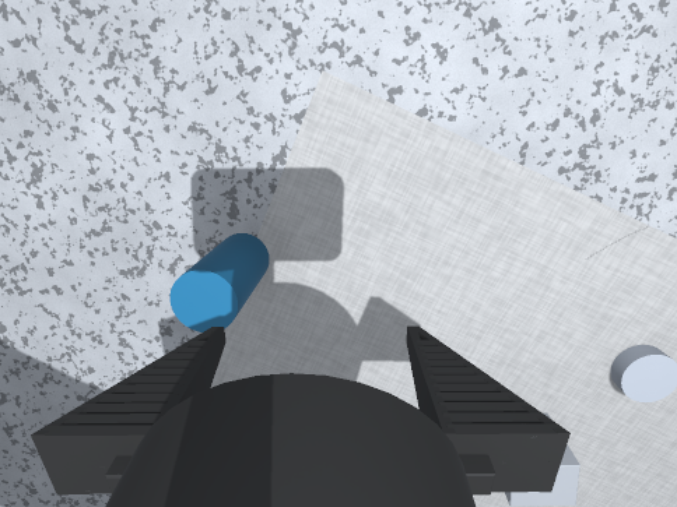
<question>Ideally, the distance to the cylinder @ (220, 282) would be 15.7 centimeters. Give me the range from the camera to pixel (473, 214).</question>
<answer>About 22 centimeters.</answer>
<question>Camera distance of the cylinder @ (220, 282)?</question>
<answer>About 17.5 centimeters.</answer>
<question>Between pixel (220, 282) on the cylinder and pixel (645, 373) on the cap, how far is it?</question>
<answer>About 24.4 centimeters.</answer>
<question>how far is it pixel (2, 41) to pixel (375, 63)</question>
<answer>About 19.6 centimeters.</answer>
